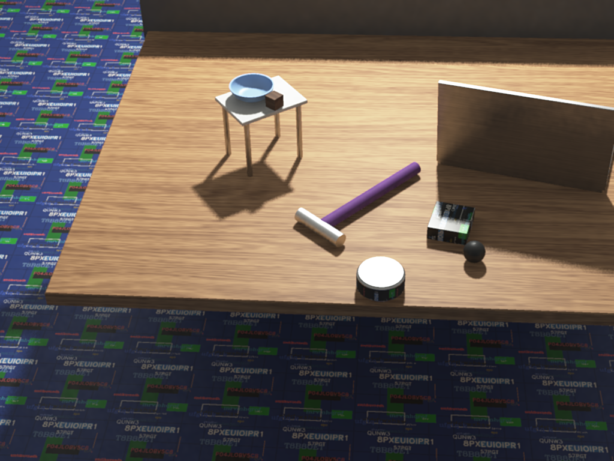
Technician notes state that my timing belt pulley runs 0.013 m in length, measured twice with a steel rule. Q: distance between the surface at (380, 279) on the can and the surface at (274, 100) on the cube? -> Around 0.44 m
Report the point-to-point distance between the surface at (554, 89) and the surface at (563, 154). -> Around 0.38 m
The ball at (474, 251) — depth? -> Around 1.87 m
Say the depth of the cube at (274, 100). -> Around 2.03 m
